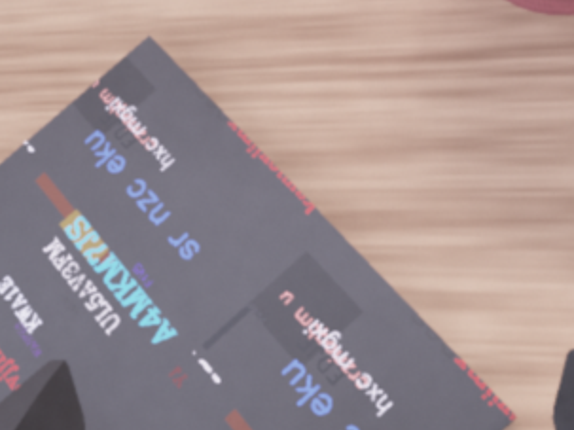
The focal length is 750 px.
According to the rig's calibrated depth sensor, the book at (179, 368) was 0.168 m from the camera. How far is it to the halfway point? 0.084 m
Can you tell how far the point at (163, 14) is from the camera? 0.213 m
